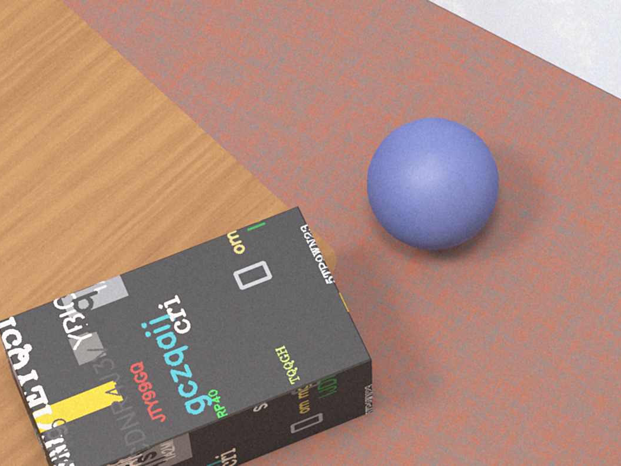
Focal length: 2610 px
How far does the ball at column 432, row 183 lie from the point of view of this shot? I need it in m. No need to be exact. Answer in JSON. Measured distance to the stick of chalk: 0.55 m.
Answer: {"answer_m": 1.3}
